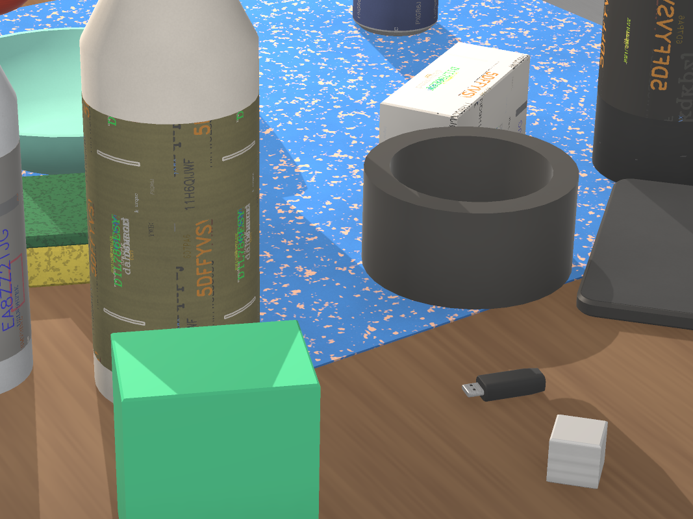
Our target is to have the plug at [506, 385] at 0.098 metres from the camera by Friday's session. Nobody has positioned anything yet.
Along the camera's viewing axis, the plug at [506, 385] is 0.816 metres out.
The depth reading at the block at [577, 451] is 0.754 metres.
